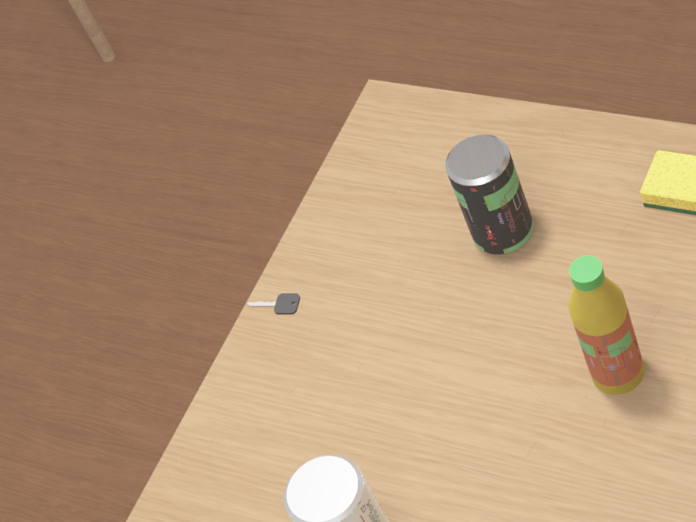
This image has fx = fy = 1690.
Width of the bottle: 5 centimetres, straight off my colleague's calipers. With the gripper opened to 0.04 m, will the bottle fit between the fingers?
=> no
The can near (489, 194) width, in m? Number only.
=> 0.06
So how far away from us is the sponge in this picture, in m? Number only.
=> 1.69
